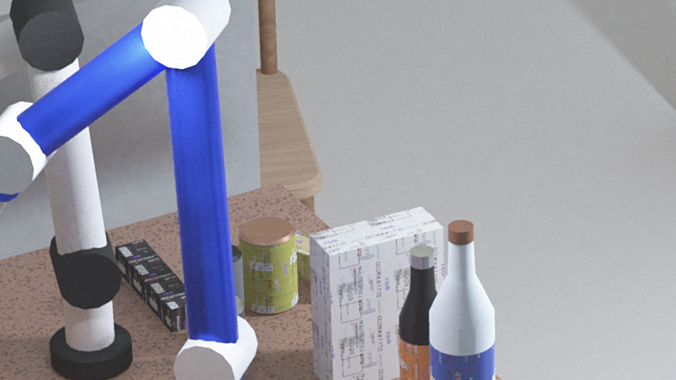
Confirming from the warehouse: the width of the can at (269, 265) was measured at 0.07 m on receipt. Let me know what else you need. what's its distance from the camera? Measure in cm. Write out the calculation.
Real size = 7.0 cm (from the question)
Edge pixels: (242, 266), (296, 264)
Size in pixels = √((296 - 242)² + (266 - 264)²) = 54 px
Focal length ≈ 3750 px
Depth = focal length × real size / size in pixels = 3750 × 7.0 / 54 = 486.1 cm
